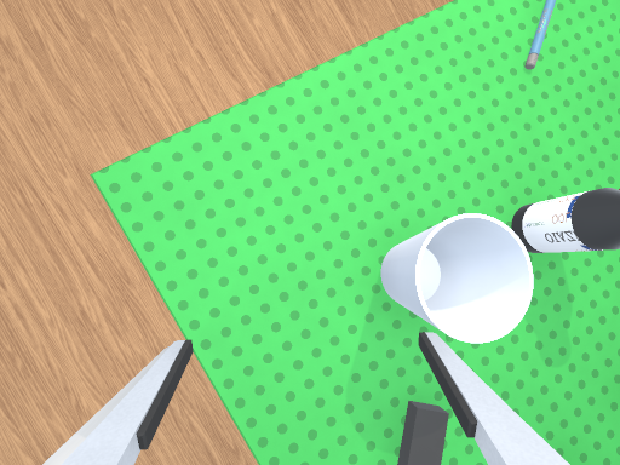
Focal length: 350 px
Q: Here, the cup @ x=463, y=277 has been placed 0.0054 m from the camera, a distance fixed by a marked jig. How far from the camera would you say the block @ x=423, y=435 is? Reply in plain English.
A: The block @ x=423, y=435 sits about 0.304 m away.
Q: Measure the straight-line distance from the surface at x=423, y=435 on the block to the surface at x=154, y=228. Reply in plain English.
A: roughly 0.294 m
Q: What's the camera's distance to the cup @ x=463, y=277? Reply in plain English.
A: It looks closer to 0.306 m, so I'd double-check that 0.0054 m.
